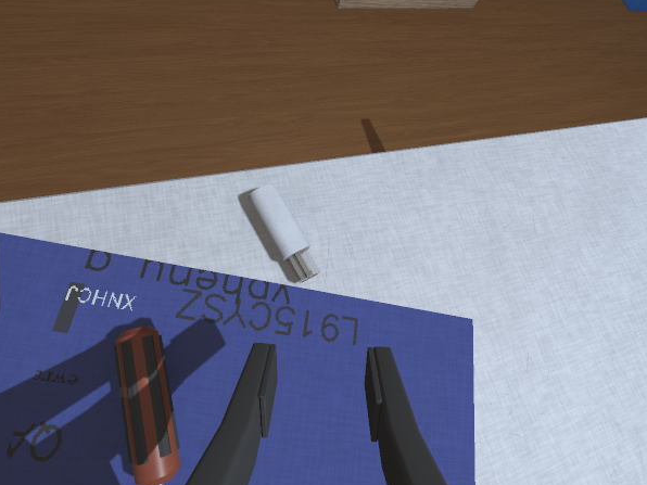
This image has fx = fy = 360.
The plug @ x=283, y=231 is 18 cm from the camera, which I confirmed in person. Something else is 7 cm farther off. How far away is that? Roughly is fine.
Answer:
That would be 25 cm.
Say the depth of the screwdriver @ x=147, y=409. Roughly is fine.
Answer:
14 cm from the camera.
